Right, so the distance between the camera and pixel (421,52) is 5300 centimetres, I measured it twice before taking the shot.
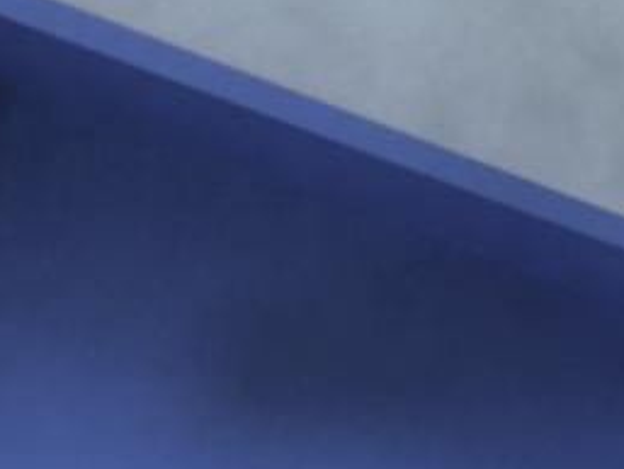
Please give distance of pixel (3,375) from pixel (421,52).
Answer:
I get 14 centimetres.
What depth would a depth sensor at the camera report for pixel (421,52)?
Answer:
It looks closer to 27 centimetres, so I'd double-check that 5300 centimetres.
